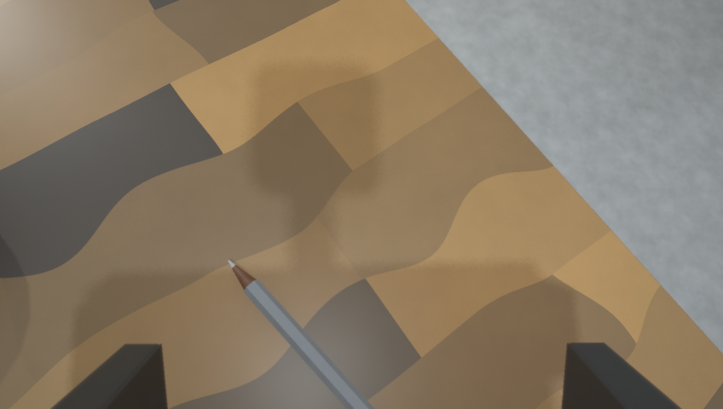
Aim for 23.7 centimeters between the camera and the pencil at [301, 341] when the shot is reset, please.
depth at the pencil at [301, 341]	21.1 centimeters
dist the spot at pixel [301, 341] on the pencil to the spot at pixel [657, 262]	139.7 centimeters
